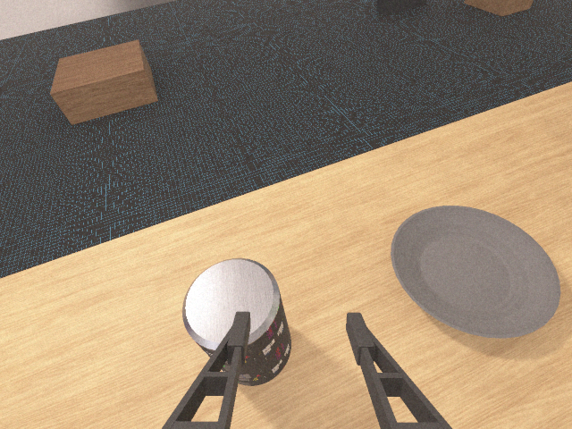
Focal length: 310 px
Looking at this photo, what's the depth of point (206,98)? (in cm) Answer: 210.6
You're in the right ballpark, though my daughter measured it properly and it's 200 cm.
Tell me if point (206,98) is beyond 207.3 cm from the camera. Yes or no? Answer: no
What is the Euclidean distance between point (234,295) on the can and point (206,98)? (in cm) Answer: 200.7
